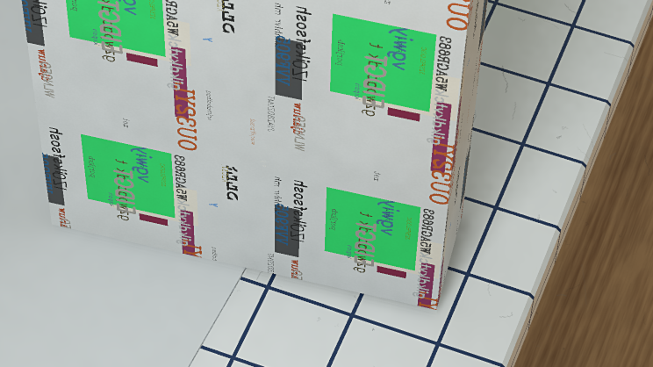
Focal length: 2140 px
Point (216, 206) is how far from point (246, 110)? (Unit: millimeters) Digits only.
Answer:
69
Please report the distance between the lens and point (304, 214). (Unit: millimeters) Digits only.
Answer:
874
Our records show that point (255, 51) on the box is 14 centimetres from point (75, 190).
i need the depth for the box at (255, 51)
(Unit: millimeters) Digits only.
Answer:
811
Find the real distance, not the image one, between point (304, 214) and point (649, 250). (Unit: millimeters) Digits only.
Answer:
983
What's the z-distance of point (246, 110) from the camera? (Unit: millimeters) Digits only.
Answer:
840
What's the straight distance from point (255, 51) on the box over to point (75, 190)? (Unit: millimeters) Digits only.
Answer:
140
